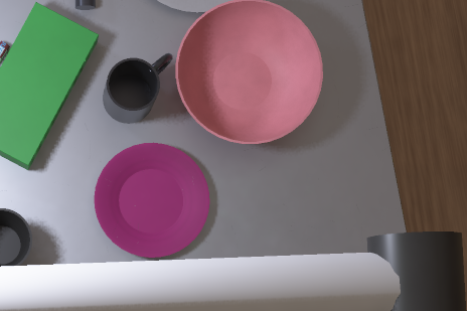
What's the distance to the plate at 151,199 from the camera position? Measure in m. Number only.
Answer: 2.15
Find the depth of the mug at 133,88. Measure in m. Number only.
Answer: 2.16
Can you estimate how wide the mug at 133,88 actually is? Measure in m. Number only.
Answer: 0.07
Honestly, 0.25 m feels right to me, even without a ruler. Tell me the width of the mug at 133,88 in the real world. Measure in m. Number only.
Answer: 0.07
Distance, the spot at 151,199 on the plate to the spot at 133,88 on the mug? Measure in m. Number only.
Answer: 0.15
